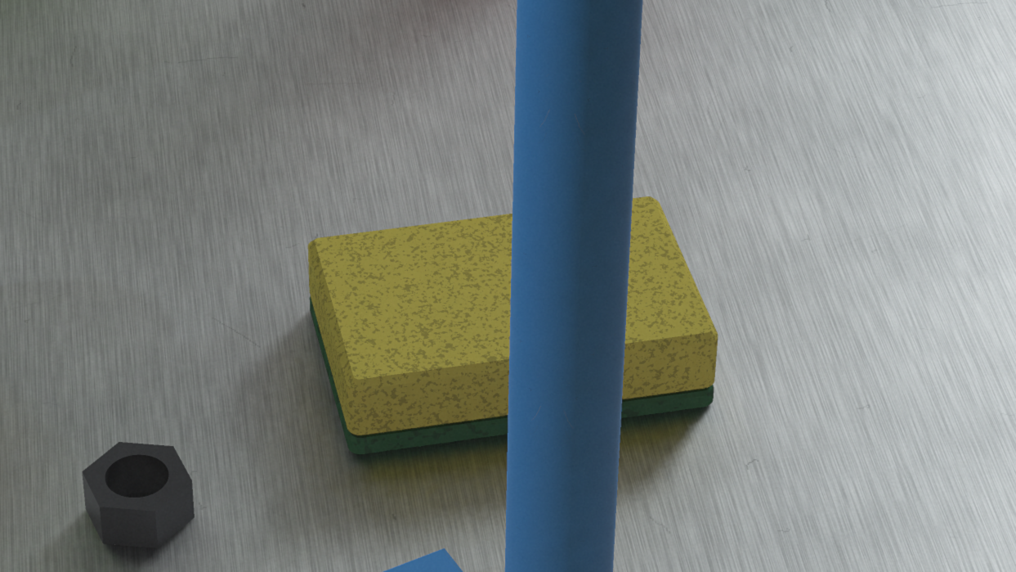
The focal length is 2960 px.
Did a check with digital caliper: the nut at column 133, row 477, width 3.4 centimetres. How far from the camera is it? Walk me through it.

Actual span: about 3.4 cm, as given
Opposite edges: (84, 498), (192, 491)
Span in pixels = sqrt((192 - 84)^2 + (498 - 491)^2) = 108 px
Distance from the camera = focal length * actual span / span in pixels = 2960 * 3.4 / 108 = 93.2 cm
